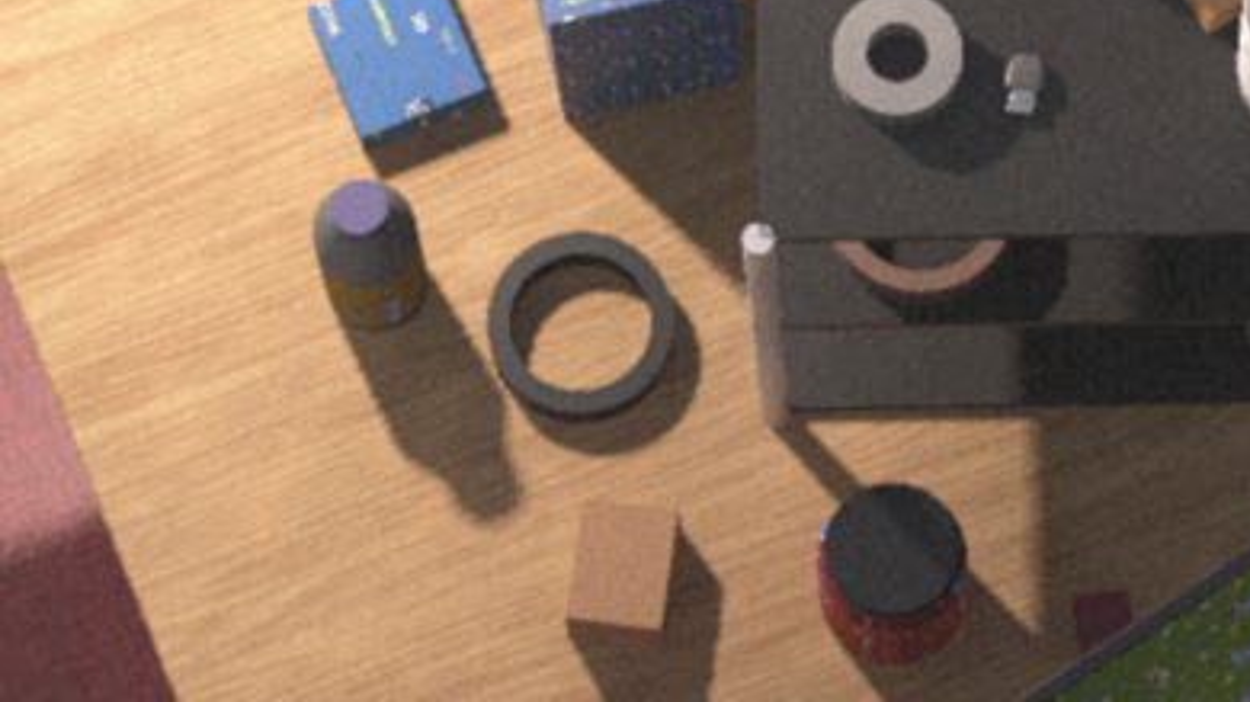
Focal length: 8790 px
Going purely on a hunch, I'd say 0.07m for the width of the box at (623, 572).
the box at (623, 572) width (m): 0.05
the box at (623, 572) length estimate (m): 0.07
